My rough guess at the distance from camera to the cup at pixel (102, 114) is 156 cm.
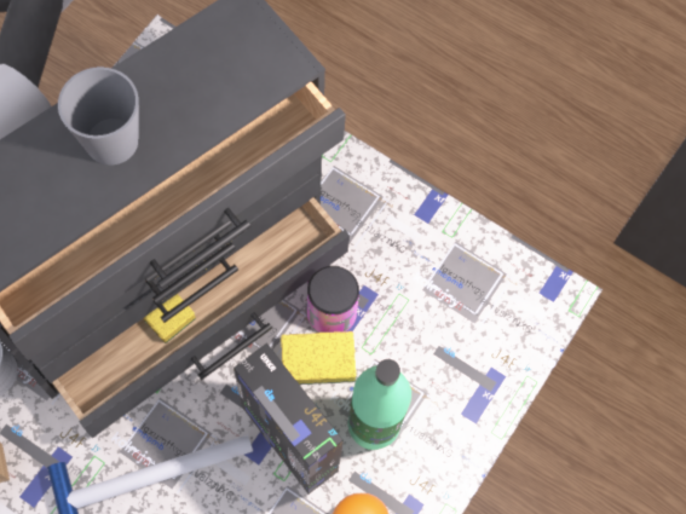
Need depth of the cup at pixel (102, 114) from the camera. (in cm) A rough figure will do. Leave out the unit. 134
